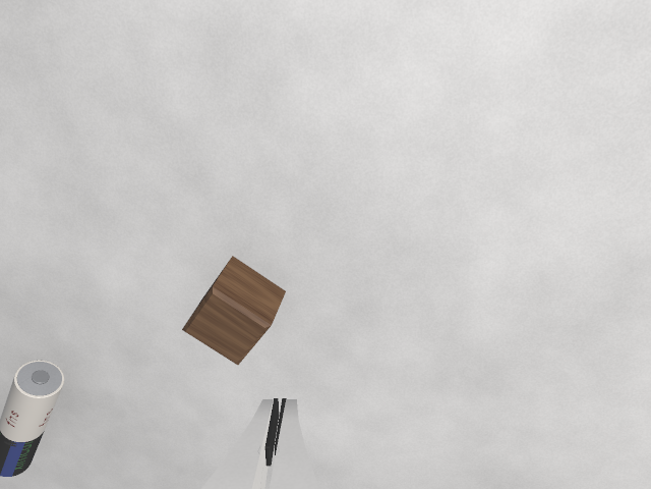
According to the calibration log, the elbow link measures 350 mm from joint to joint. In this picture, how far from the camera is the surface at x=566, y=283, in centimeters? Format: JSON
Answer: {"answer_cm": 19.2}
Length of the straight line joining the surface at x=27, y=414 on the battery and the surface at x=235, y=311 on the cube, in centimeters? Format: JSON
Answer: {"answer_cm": 13.1}
